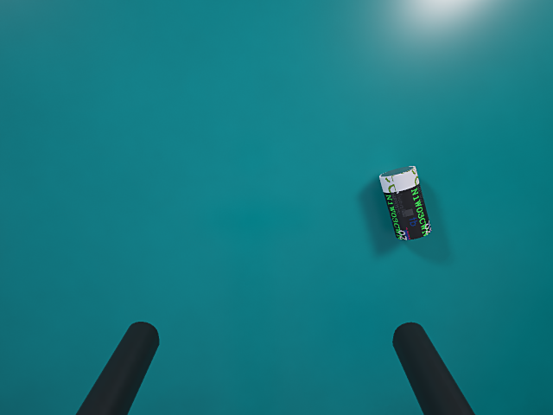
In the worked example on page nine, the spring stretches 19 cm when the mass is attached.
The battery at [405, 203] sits 22.7 cm from the camera.
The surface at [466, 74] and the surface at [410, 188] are 10.1 cm apart.
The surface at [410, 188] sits 22.5 cm from the camera.
